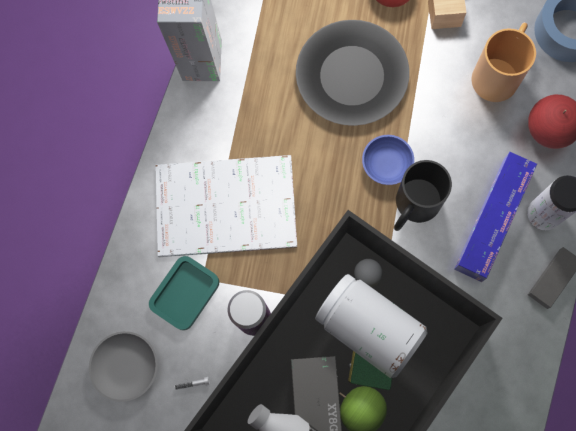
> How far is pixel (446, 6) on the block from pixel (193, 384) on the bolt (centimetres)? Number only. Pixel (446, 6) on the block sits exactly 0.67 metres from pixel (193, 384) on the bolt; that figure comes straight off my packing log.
67
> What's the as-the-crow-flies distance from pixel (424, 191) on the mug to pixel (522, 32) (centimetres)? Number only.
26.6
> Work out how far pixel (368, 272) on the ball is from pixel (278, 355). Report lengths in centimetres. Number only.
17.5
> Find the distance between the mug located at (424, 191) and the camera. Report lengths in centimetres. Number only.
118
